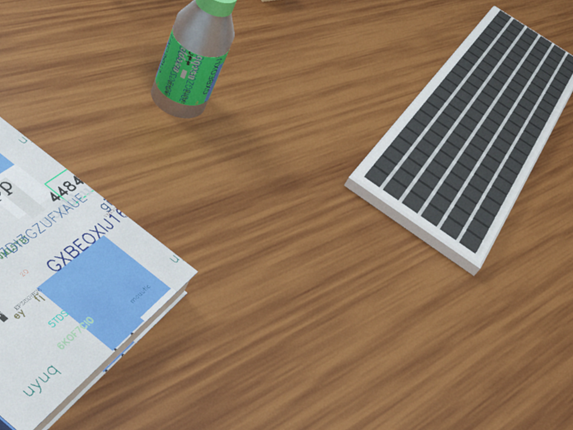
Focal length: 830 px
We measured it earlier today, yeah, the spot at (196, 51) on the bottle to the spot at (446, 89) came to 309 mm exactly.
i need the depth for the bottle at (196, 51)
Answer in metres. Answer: approx. 0.646 metres
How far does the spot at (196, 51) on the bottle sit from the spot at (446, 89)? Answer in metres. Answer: 0.309 metres
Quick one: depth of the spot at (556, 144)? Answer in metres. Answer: approx. 0.89 metres
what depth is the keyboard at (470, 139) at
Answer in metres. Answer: approx. 0.81 metres
